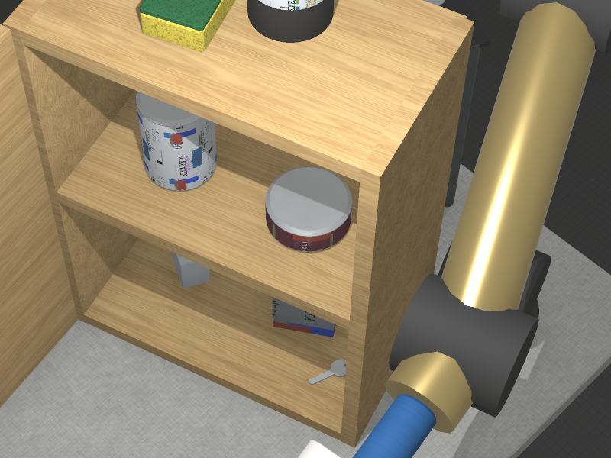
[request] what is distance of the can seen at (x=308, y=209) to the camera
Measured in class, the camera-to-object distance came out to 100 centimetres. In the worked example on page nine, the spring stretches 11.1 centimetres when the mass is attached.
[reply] 100 centimetres
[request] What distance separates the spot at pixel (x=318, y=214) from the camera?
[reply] Around 99.7 centimetres
